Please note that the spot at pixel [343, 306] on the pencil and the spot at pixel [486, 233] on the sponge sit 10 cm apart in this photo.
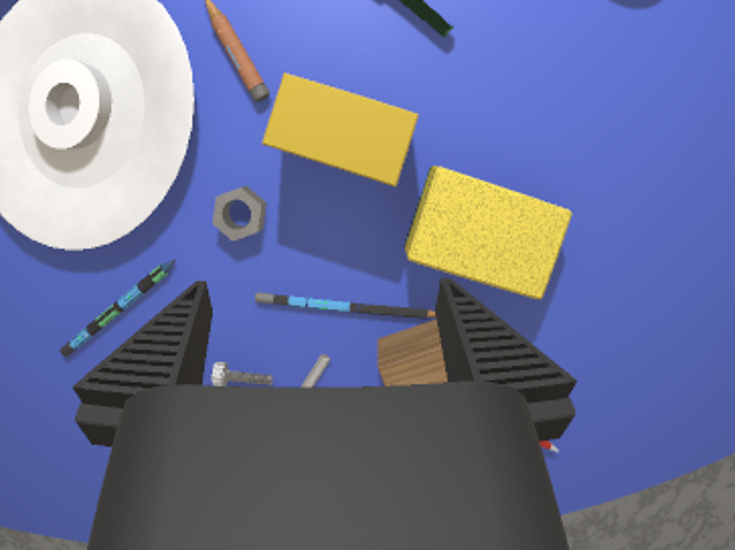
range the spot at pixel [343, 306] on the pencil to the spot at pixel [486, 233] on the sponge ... 10 cm
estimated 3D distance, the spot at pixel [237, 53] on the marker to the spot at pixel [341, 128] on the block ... 10 cm
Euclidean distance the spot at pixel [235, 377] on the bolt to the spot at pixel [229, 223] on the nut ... 10 cm
